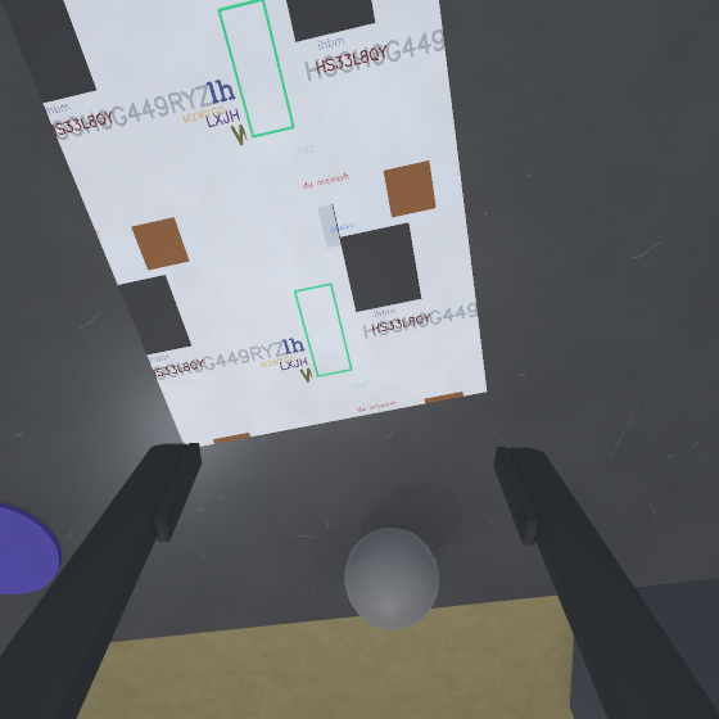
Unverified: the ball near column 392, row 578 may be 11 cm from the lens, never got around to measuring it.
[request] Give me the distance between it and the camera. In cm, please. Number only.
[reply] 34.4
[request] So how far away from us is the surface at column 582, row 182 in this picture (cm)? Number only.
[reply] 29.9
